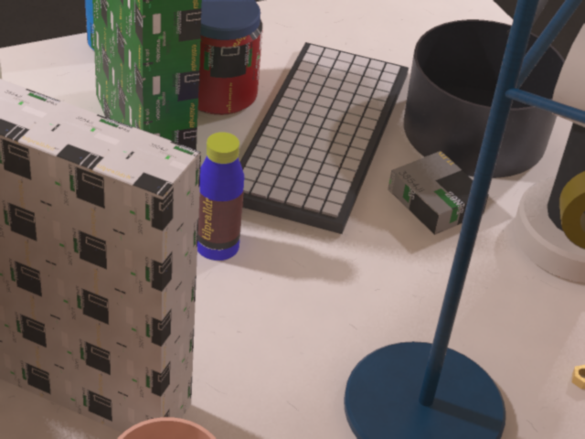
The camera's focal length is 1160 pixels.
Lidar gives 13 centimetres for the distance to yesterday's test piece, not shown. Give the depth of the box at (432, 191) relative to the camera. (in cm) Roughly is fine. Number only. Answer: 120
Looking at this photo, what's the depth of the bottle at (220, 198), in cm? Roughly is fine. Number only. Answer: 108
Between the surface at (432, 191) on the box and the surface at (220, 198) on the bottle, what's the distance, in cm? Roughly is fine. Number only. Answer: 24
